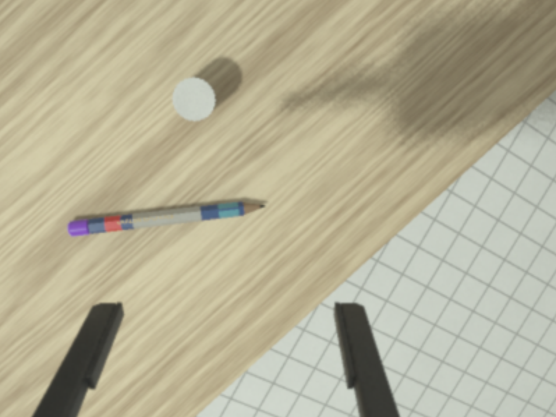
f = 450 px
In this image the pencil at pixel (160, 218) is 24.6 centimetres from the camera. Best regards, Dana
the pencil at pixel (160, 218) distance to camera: 24.6 centimetres
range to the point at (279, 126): 25.6 centimetres
